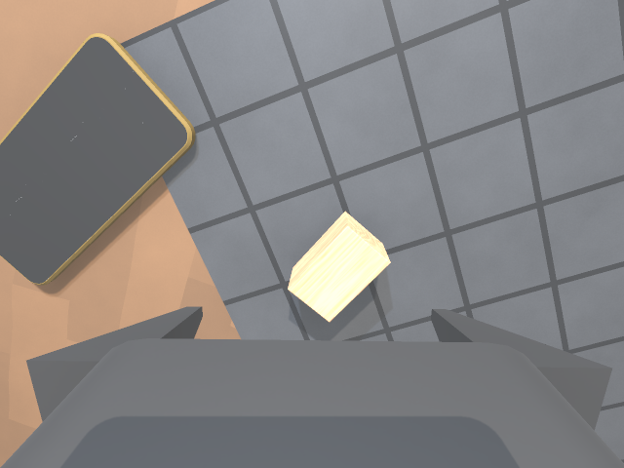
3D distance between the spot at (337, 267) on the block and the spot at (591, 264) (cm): 15.2
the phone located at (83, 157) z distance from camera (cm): 19.4
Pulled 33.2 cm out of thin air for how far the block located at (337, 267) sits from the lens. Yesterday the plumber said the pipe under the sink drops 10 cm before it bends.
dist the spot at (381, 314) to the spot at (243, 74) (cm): 16.1
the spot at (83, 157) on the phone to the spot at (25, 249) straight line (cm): 7.2
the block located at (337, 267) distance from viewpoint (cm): 18.3
